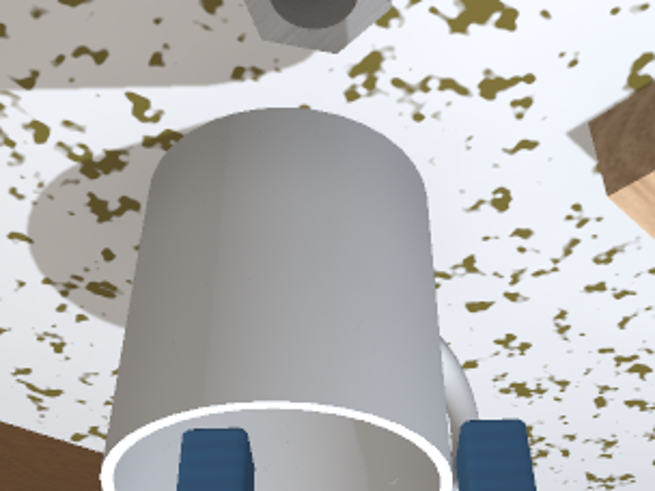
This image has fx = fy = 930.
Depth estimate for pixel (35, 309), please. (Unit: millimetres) 337 mm
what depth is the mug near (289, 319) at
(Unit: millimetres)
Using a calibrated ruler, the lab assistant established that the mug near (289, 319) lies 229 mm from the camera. 229 mm
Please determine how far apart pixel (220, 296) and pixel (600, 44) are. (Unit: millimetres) 127 mm
